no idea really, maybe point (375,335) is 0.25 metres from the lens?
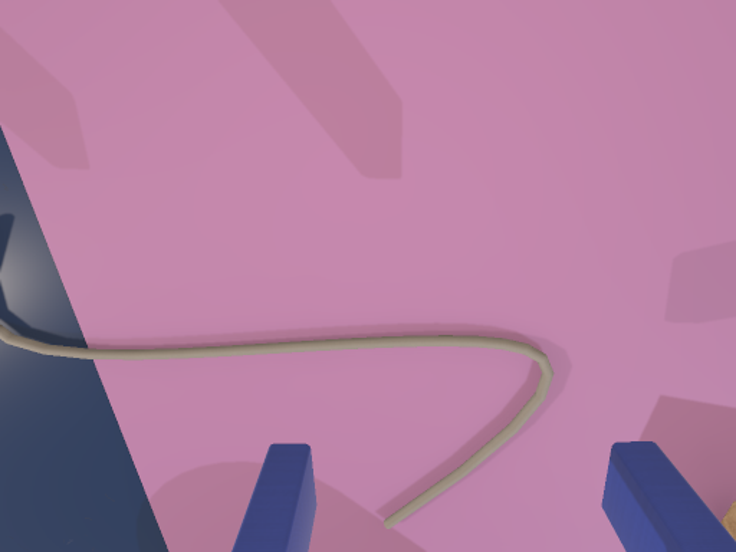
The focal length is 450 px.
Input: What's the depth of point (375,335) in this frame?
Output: about 0.144 metres
